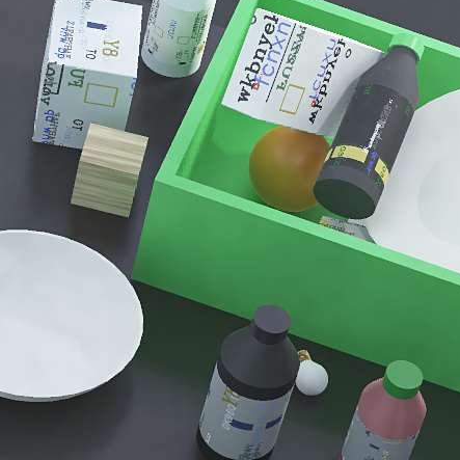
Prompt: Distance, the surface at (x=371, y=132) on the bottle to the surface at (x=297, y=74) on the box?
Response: 0.08 m.

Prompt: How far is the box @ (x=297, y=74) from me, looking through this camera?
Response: 2 m.

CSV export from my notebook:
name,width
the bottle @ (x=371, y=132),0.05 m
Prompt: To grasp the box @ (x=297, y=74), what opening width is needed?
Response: 0.08 m.

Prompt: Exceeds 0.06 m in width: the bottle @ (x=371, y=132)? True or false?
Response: False.

